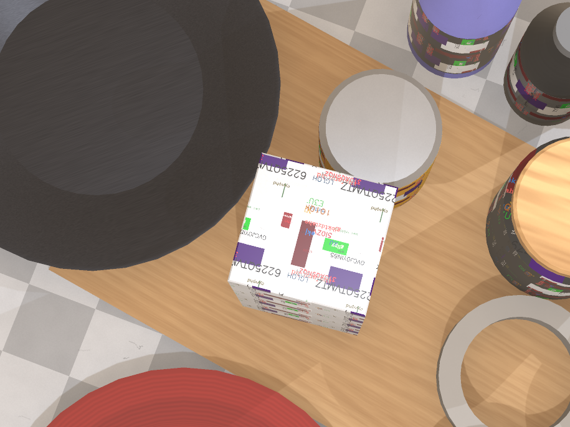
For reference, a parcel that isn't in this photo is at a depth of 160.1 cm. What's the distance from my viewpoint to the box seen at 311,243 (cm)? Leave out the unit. 94.1
